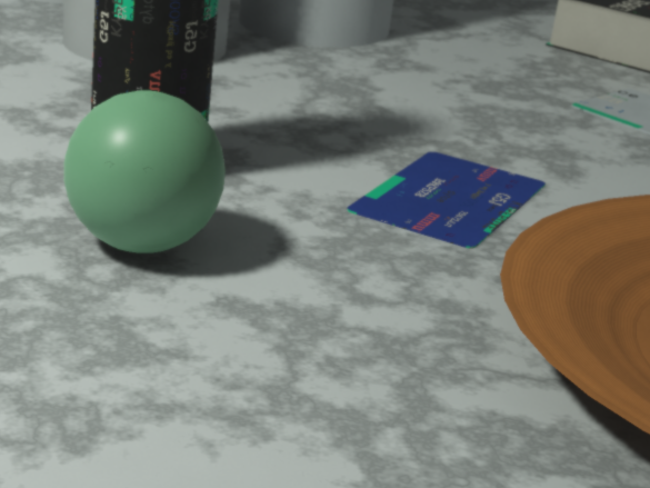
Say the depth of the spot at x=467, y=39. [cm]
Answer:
Roughly 75.8 cm.
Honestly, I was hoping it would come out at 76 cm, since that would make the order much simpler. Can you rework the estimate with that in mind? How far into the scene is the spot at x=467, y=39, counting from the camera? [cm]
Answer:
Roughly 75.8 cm.
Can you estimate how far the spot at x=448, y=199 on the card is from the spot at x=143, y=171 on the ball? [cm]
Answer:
Roughly 15.5 cm.
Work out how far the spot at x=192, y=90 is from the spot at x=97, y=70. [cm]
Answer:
Roughly 3.9 cm.
